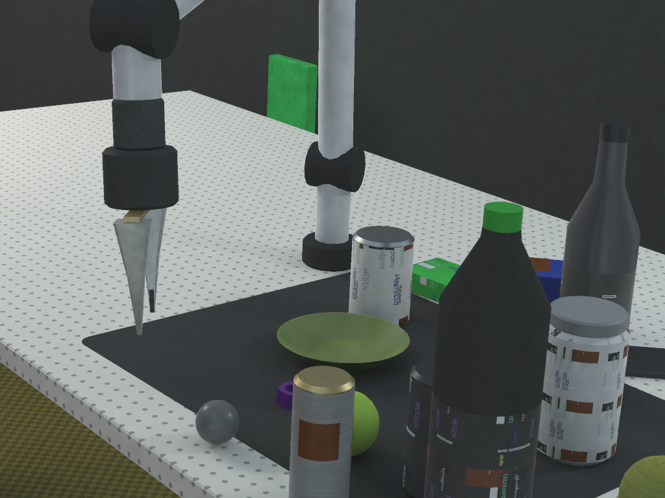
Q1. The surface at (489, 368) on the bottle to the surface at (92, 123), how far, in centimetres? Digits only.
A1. 163.8

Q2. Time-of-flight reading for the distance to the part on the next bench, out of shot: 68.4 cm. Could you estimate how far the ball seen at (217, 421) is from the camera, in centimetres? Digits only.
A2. 129.8

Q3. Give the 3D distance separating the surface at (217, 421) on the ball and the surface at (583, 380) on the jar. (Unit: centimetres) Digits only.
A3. 35

